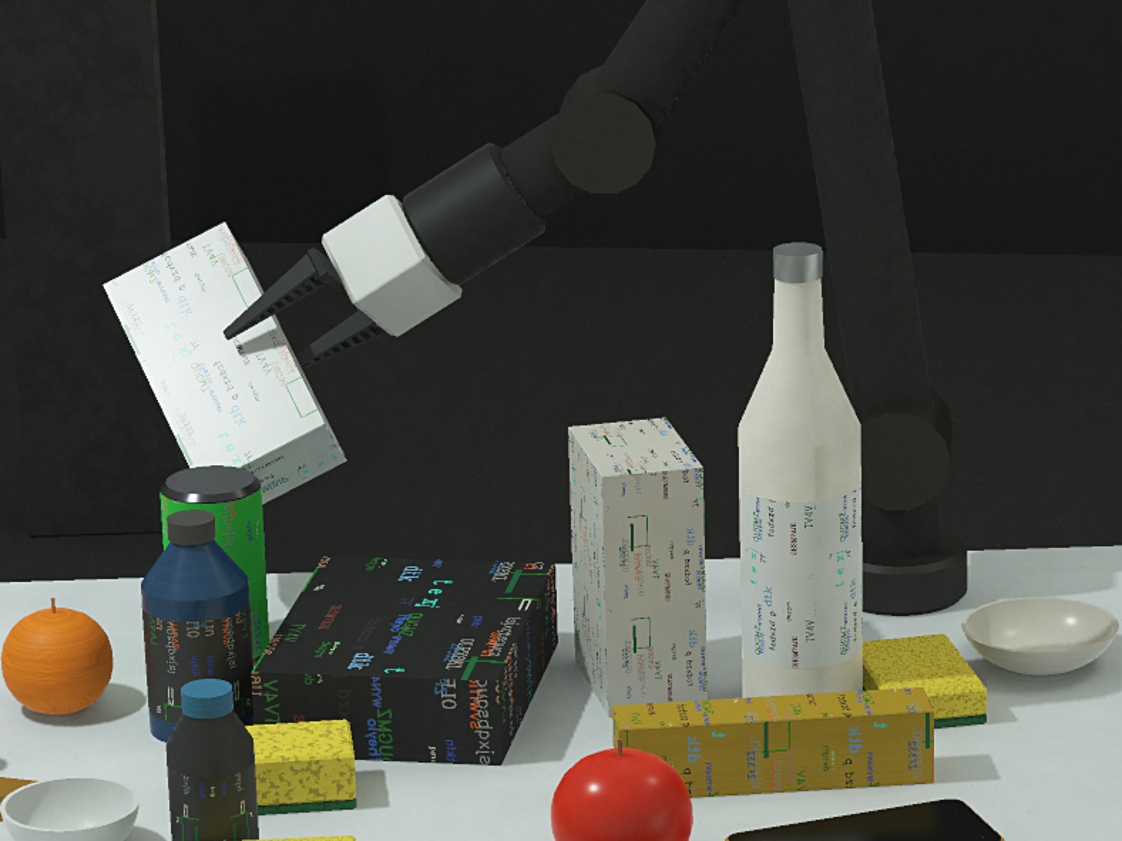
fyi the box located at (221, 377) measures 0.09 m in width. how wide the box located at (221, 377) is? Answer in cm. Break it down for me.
Actual size = 9.0 cm (as stated)
There's nothing to calculate: the width is 9.0 cm.
